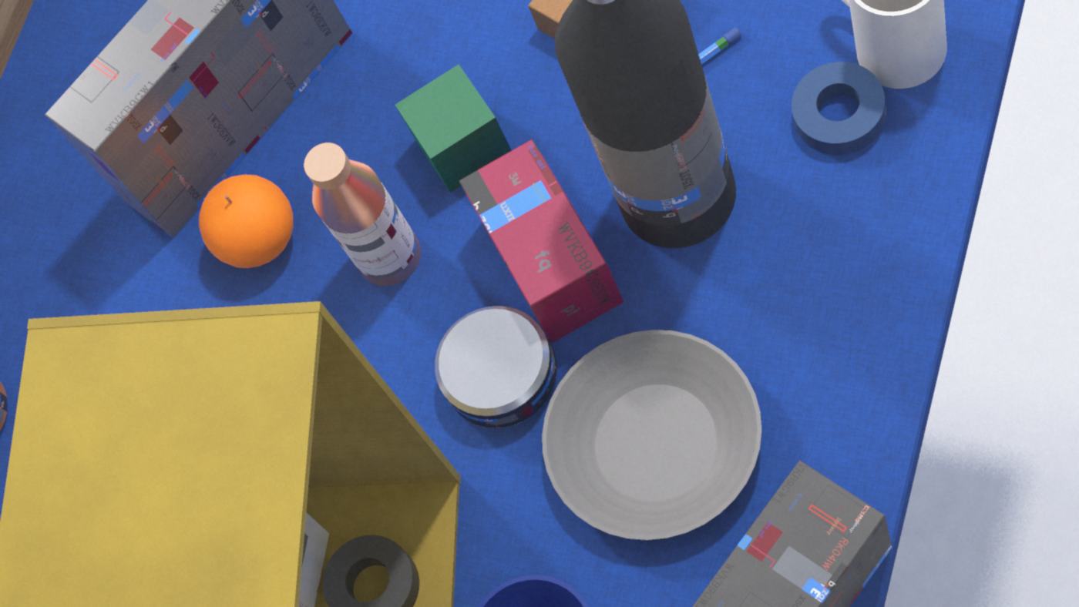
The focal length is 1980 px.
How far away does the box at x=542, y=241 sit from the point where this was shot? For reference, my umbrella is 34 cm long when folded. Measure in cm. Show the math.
Real span: about 6.1 cm
Endpoints: (504, 262), (580, 219)
Span in the image = sqrt((580 - 504)^2 + (262 - 219)^2) = 87 px
Depth = focal length * real span / span in the image = 1980 * 6.1 / 87 = 138.8 cm
